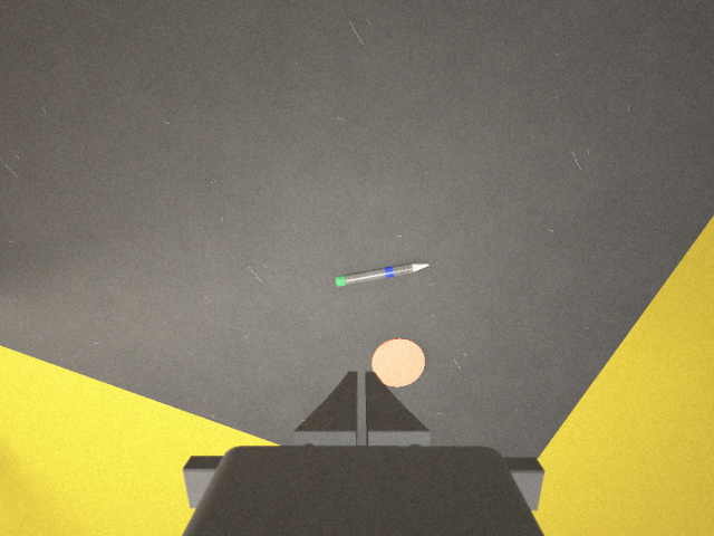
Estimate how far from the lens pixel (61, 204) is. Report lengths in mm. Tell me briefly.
It's about 399 mm away.
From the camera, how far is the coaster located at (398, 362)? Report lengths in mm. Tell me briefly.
I'd estimate 469 mm.
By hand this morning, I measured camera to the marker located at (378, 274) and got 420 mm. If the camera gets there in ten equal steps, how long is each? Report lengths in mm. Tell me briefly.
That comes to 42 mm.
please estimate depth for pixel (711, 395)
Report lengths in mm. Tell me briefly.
Depth: 1600 mm.
